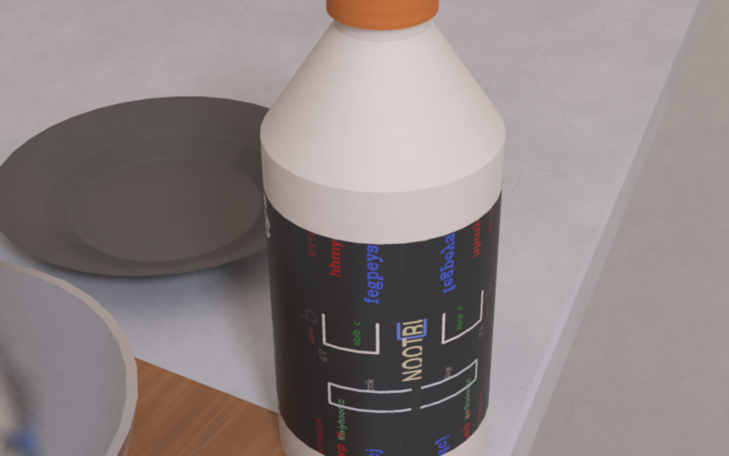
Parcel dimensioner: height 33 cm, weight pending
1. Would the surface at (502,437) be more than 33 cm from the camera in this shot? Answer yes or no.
Yes
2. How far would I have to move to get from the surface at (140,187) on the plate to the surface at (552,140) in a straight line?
19 cm
